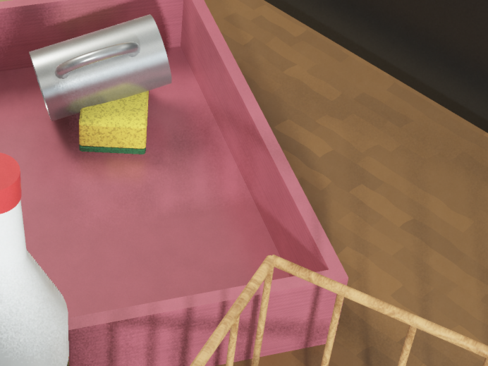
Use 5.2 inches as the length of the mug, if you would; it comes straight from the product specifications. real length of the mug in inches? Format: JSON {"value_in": 5.2}
